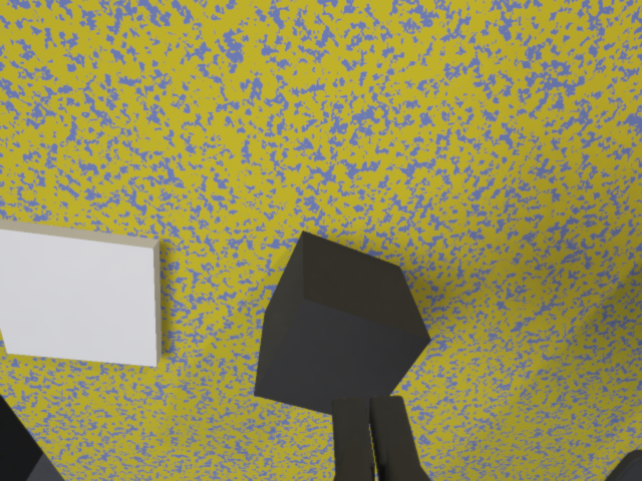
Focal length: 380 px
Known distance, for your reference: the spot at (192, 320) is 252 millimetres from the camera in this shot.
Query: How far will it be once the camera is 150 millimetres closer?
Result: It works out to 102 millimetres.
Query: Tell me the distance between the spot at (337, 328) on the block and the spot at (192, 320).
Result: Straight line: 121 millimetres.
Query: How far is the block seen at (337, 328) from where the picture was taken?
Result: 175 millimetres.
